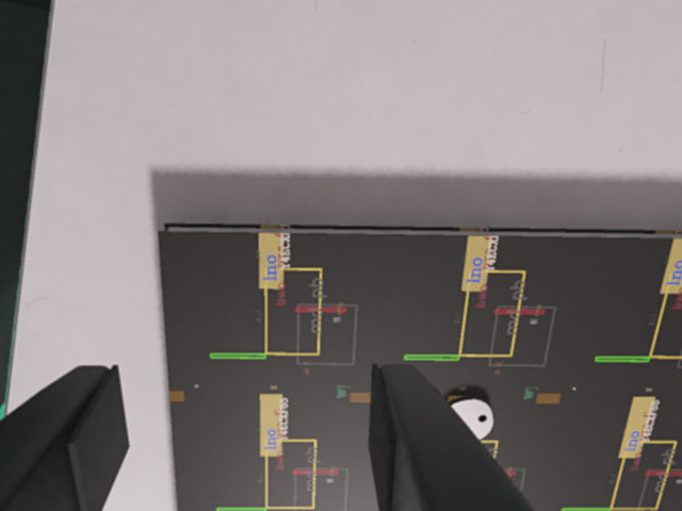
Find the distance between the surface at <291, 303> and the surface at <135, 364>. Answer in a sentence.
The segment joining the surface at <291, 303> and the surface at <135, 364> has a length of 77 millimetres.
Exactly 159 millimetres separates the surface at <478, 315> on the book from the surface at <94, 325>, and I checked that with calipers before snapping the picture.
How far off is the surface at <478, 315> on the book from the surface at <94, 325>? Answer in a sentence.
The straight-line distance between the surface at <478, 315> on the book and the surface at <94, 325> is 159 millimetres.
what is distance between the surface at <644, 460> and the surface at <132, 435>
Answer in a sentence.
Measured in 3D, the distance from the surface at <644, 460> to the surface at <132, 435> is 230 millimetres.
